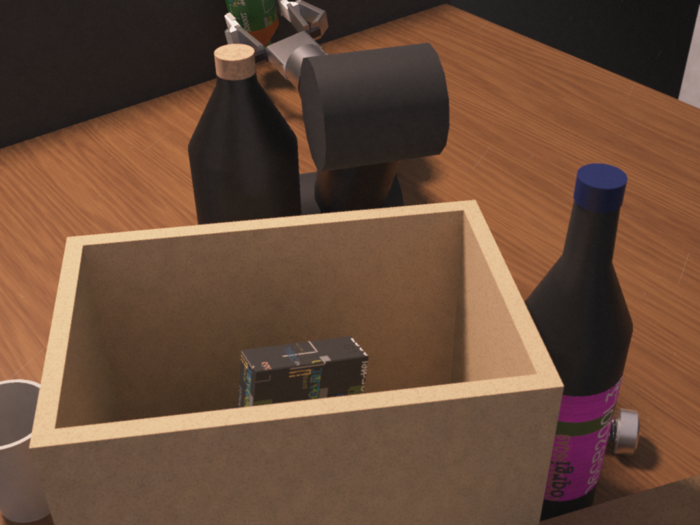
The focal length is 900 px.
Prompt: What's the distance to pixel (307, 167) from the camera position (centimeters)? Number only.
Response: 114.8

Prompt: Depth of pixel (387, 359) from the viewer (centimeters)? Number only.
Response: 74.9

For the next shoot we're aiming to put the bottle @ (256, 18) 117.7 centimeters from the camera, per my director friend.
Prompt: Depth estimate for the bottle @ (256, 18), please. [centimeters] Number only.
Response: 124.1

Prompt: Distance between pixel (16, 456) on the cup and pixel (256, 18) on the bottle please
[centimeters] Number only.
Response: 75.9

